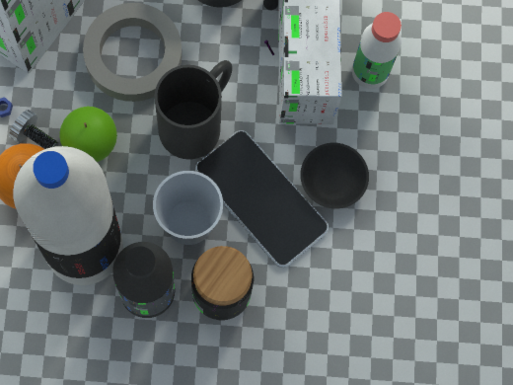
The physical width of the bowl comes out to 0.08 metres.
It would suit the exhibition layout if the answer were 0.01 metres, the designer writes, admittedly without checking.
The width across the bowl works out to 0.08 metres.
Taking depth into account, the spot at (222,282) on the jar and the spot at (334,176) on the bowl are 0.21 metres apart.
